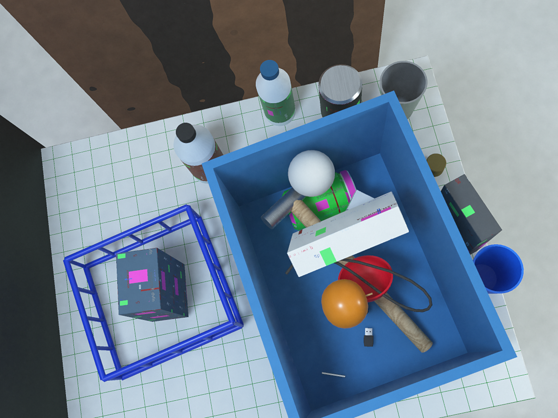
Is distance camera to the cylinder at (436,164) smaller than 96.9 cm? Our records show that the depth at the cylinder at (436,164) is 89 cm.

Yes.

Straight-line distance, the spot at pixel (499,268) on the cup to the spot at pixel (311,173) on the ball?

The straight-line distance between the spot at pixel (499,268) on the cup and the spot at pixel (311,173) on the ball is 32 cm.

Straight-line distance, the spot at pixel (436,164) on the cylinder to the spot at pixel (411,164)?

The 3D distance between the spot at pixel (436,164) on the cylinder and the spot at pixel (411,164) comes to 15.8 cm.

